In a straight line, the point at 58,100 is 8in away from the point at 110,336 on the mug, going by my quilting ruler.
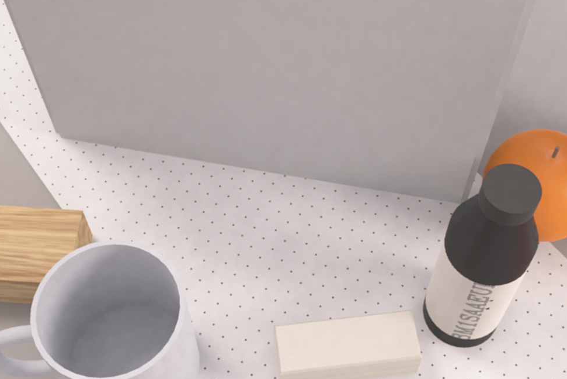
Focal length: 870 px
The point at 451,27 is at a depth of 22.2in.
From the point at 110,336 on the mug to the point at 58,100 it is 8in.
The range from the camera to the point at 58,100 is 28.6in.
